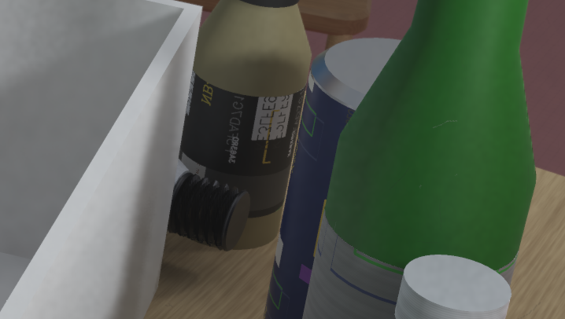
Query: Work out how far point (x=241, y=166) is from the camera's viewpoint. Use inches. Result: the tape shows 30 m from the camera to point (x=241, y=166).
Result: About 30 in, going by the photo. Is 30 m a typo?
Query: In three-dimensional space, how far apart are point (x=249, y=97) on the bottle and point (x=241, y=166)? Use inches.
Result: About 1.2 in
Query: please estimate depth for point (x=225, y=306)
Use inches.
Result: About 29.1 in
